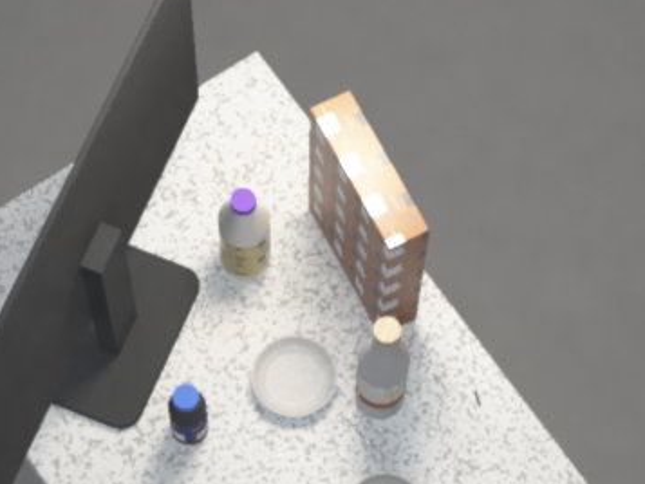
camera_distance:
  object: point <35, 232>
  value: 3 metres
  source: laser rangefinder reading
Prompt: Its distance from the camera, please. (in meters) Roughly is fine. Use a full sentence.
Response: Point <35, 232> has a depth from the camera of 3 metres.

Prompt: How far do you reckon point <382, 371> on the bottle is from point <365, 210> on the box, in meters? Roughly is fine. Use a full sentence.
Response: Between point <382, 371> on the bottle and point <365, 210> on the box, the distance is 0.2 metres.

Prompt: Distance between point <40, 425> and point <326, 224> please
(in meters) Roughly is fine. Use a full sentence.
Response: The distance from point <40, 425> to point <326, 224> is 0.5 metres.

